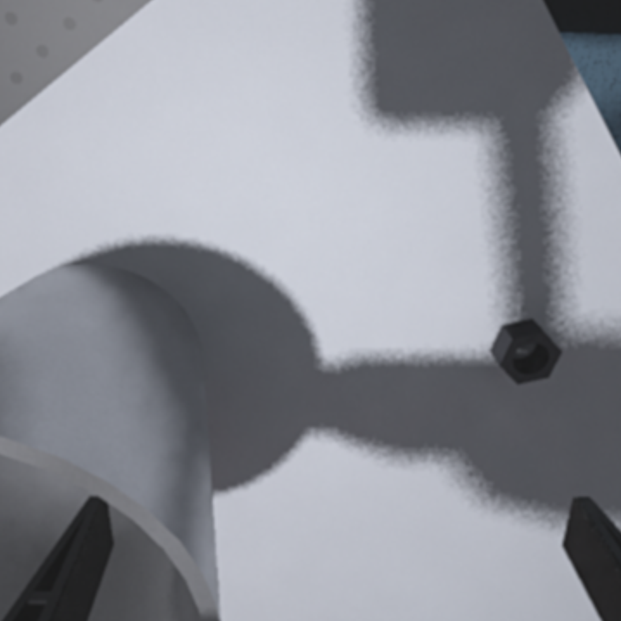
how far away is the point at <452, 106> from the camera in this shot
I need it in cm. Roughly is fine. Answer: 14cm
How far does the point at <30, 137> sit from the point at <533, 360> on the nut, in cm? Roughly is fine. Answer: 16cm
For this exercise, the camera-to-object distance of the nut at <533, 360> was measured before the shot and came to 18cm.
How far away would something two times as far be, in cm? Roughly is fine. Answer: 36cm
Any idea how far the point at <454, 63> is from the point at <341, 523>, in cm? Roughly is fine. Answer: 16cm
